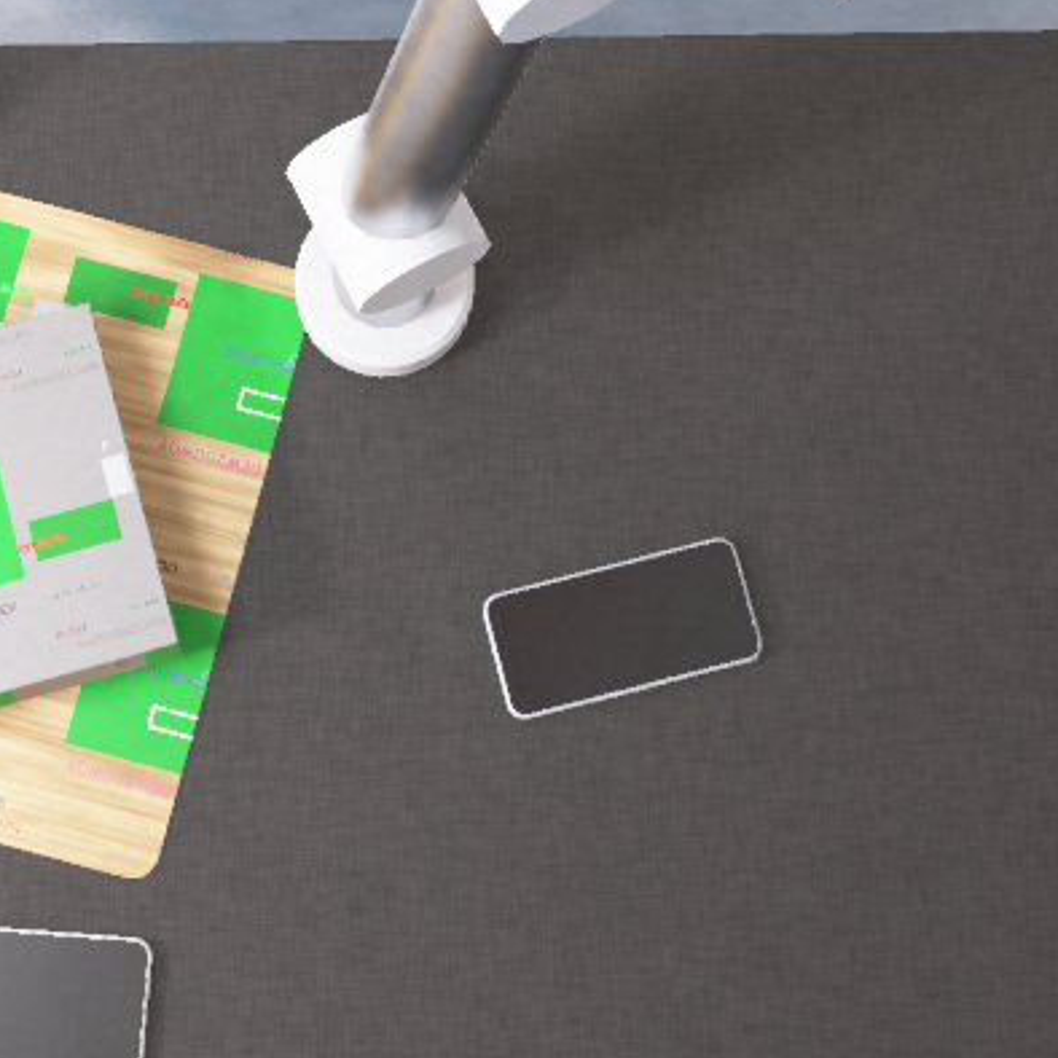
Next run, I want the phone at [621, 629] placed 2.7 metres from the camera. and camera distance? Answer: 2.11 metres.
